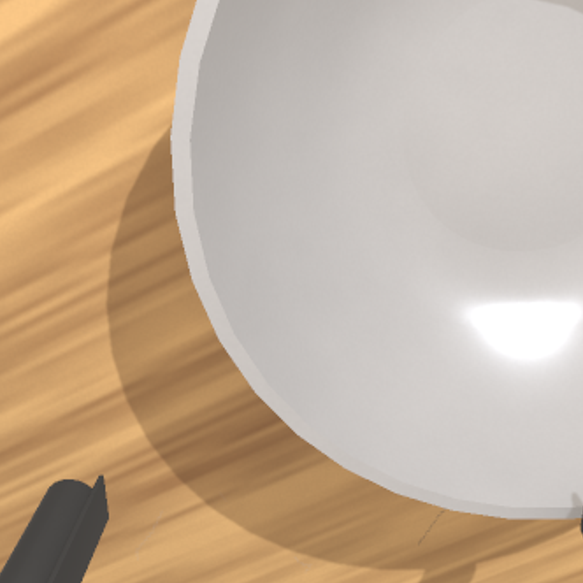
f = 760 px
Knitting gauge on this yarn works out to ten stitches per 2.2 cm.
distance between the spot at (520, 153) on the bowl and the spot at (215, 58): 7.6 cm
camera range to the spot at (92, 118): 16.7 cm
